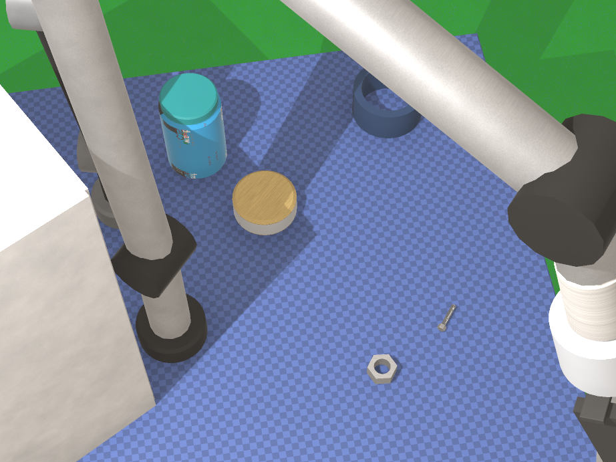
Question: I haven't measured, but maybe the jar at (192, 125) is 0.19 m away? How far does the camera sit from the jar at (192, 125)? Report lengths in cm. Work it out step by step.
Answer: Physical size ~ 7.8 cm
Edge pixels: (162, 130), (222, 120)
Apparent size = sqrt((222 - 162)**2 + (130 - 120)**2) = 61 px
Focal length ~ 1120 px
Distance = focal length * physical size / apparent size = 1120 * 7.8 / 61 = 143.2 cm
